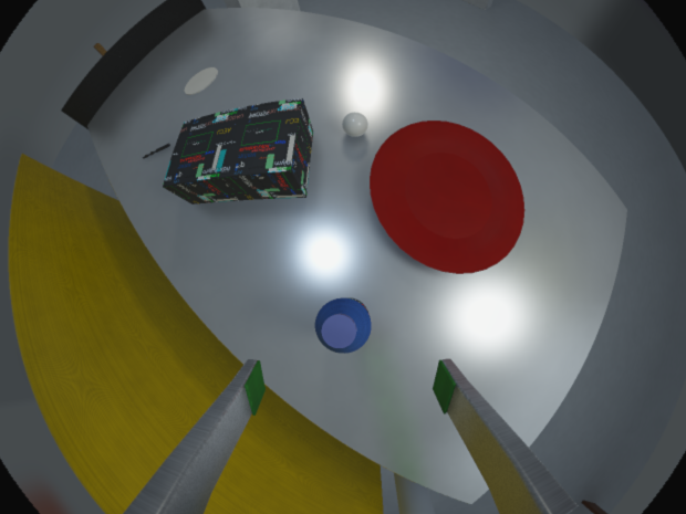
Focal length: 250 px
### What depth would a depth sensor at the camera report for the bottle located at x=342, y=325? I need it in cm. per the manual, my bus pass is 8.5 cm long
The camera is separated from the bottle located at x=342, y=325 by 20.6 cm.

